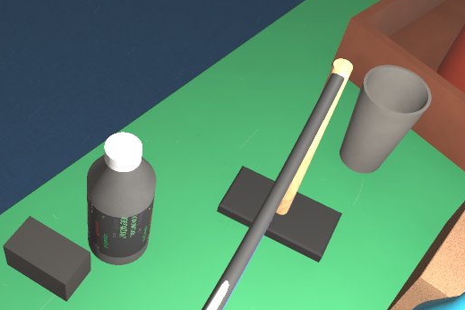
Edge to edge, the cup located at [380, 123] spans 58 millimetres.
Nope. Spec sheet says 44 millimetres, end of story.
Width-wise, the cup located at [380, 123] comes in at 44 millimetres.
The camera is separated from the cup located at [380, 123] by 473 millimetres.
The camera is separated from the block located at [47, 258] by 433 millimetres.
